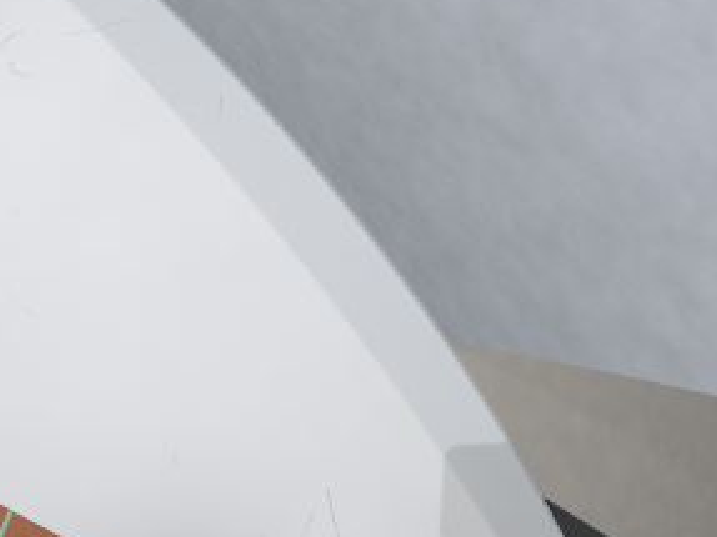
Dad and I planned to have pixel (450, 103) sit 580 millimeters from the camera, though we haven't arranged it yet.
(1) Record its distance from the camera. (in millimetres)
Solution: 587 millimeters
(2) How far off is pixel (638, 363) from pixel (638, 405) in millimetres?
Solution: 879 millimeters
